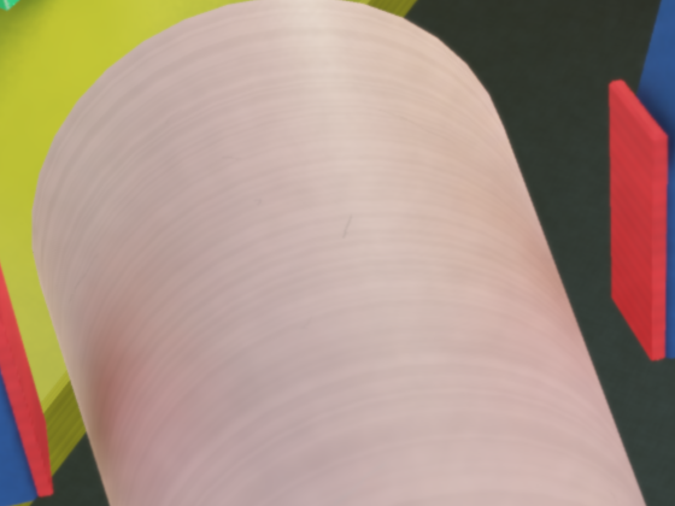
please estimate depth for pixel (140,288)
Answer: 18.5 centimetres.
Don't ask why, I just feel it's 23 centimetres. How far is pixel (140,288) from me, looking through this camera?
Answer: 18.5 centimetres.
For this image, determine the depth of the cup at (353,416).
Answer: 15.6 centimetres.
